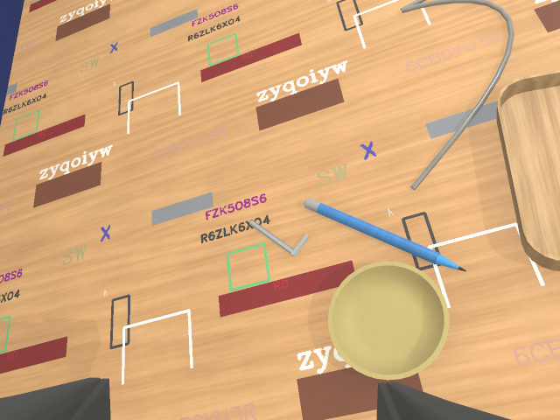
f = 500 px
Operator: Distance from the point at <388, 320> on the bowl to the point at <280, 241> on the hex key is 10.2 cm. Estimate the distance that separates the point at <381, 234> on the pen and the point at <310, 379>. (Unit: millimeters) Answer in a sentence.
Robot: A string stretched from the point at <381, 234> on the pen to the point at <310, 379> would measure 111 millimetres.
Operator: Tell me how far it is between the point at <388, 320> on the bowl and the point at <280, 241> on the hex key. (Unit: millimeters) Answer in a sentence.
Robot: Measured point to point, the point at <388, 320> on the bowl and the point at <280, 241> on the hex key are 102 millimetres apart.
